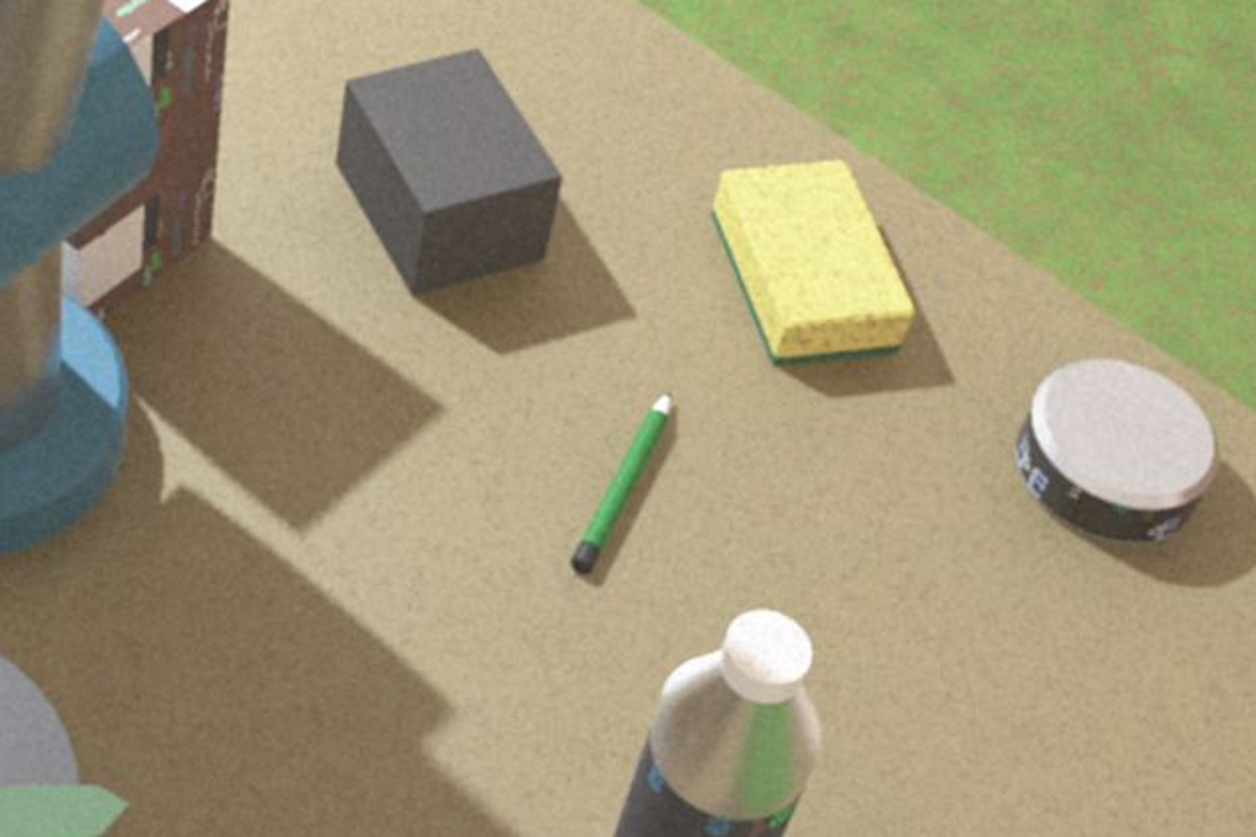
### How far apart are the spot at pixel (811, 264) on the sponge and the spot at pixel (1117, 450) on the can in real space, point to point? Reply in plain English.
Roughly 16.3 cm.

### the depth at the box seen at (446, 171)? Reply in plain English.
Estimated at 119.6 cm.

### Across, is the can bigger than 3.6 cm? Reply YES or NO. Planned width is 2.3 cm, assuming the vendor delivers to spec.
YES

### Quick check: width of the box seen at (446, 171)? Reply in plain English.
About 9.1 cm.

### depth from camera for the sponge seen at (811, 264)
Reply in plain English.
It's about 121.1 cm away.

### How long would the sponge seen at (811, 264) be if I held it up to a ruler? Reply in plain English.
I'd say 10.4 cm.

